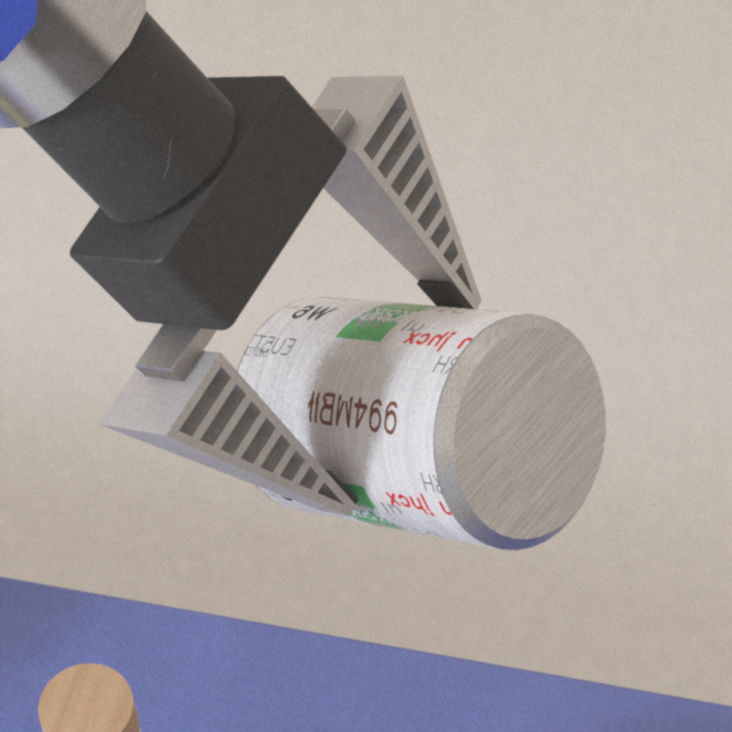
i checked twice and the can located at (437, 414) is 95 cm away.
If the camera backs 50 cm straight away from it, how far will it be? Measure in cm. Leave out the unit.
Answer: 145
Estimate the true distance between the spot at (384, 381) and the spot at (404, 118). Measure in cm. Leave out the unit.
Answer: 10.8
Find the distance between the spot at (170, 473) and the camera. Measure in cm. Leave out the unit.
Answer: 278.5
